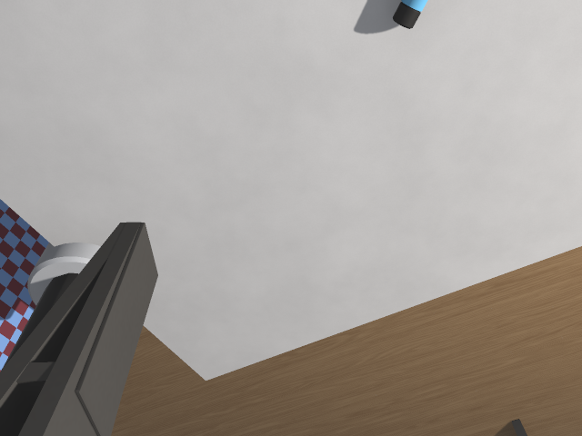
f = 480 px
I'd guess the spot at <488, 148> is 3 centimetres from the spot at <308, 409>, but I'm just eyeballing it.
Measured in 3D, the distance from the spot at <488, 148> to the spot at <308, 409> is 187 centimetres.
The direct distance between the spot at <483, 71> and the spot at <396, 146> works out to 7 centimetres.
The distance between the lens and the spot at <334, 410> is 201 centimetres.
